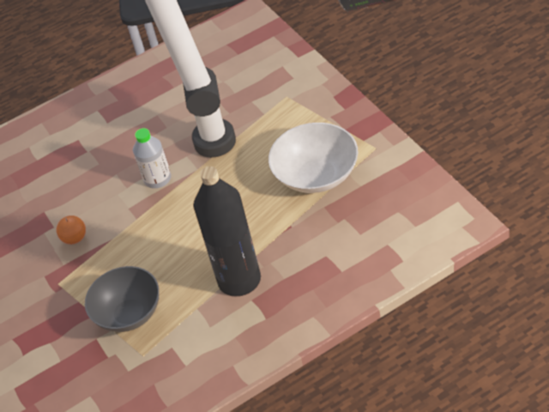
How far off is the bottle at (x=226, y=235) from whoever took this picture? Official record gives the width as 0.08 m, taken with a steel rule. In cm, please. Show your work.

True span: about 8.0 cm (from the question)
Edge pixels: (202, 238), (247, 224)
Span in pixels = sqrt((247 - 202)^2 + (238 - 224)^2) = 47 px
Focal length: about 1060 px
Distance = focal length * true span / span in pixels = 1060 * 8.0 / 47 = 180.4 cm
